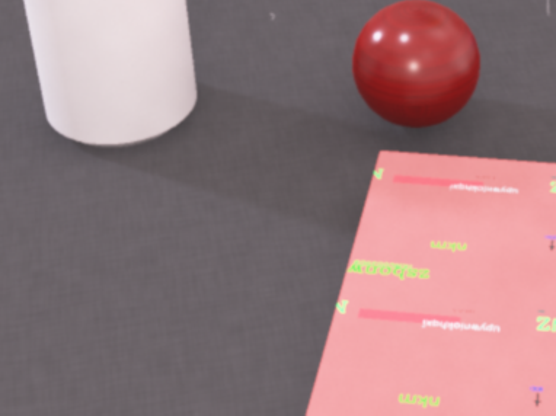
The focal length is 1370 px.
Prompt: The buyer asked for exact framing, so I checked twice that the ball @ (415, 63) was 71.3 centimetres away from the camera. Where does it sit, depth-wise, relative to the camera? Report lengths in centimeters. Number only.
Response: 71.3

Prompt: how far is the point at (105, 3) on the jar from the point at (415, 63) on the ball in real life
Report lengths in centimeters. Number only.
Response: 16

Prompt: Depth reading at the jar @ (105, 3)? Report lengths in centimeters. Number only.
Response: 68.6

